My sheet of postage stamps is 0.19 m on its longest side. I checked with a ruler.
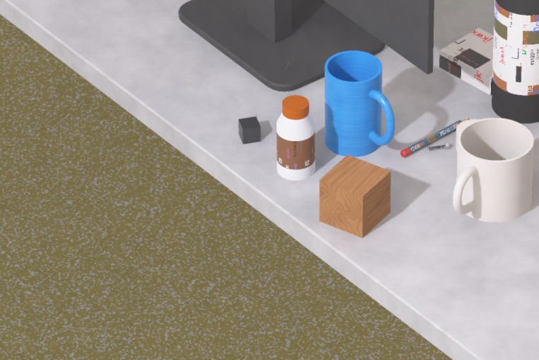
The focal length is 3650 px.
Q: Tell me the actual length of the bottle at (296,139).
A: 0.1 m
